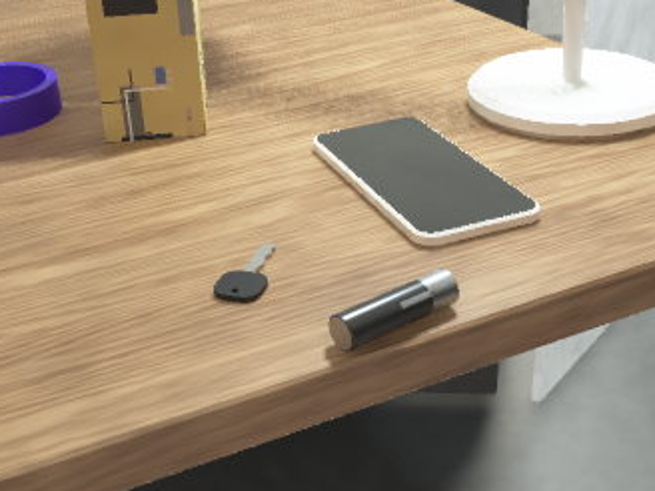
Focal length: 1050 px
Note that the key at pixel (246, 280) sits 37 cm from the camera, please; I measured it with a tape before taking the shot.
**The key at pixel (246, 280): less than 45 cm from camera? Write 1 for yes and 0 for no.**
1

